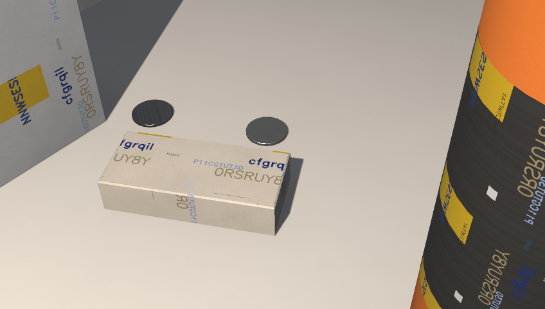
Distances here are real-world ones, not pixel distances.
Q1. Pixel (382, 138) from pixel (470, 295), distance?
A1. 172 millimeters

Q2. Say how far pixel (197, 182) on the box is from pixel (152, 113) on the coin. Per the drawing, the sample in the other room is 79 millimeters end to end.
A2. 89 millimeters

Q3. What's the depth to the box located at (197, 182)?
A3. 318 millimeters

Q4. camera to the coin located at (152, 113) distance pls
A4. 389 millimeters

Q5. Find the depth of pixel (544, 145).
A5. 161 millimeters

